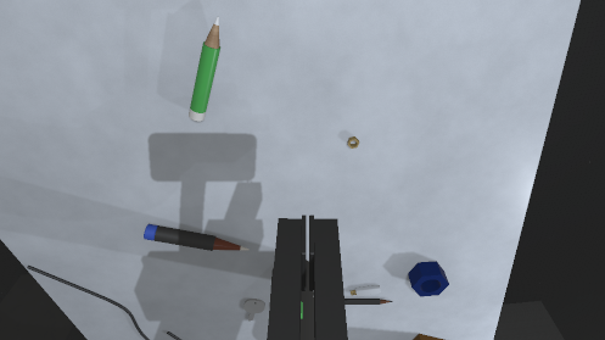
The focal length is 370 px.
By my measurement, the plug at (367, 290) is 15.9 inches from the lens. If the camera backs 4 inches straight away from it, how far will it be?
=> 19.9 inches.
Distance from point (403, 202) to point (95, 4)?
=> 11 inches.
